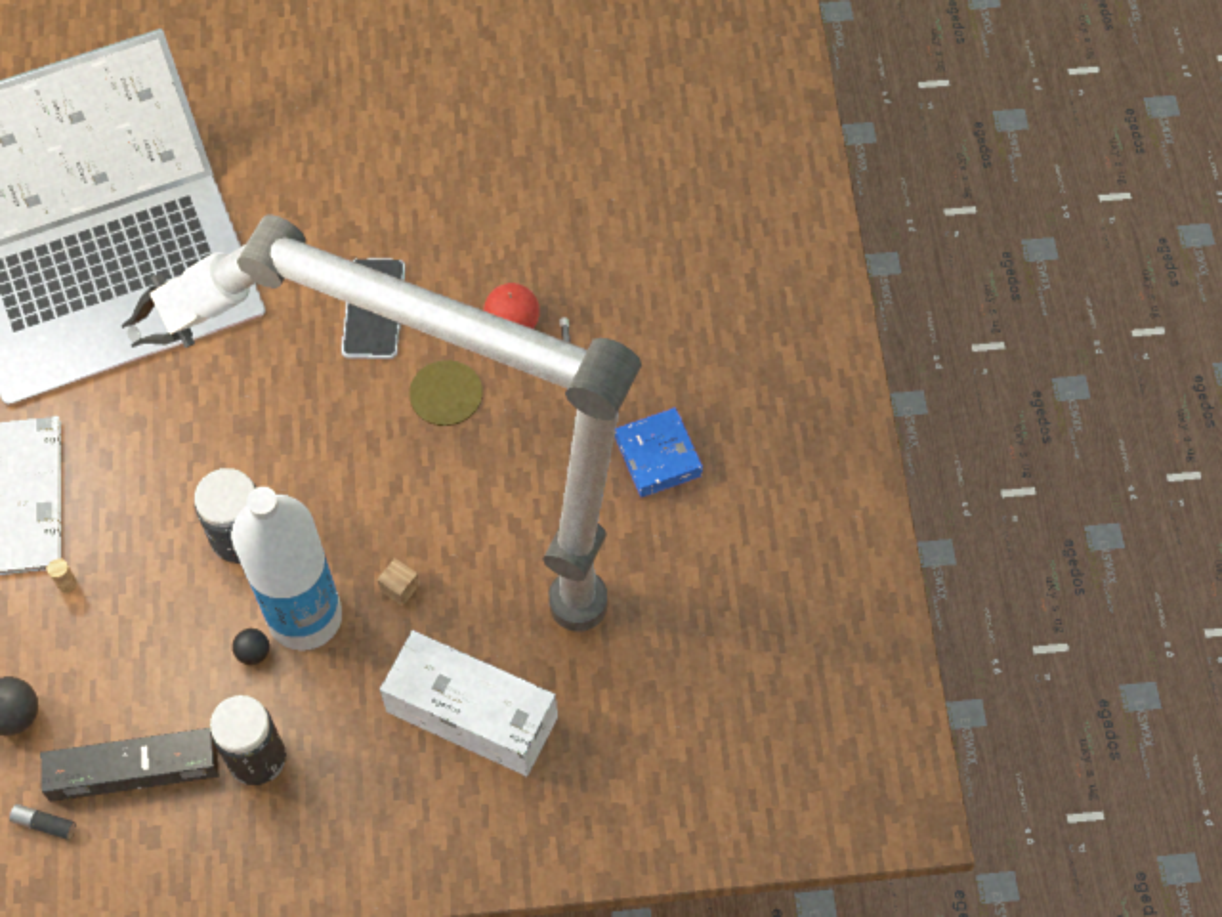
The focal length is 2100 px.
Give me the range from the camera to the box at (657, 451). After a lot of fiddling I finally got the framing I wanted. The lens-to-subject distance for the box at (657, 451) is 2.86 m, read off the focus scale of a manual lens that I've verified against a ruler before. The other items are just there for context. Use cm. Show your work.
Distance = 286.0 cm (your figure)
Answer: 286.0 cm
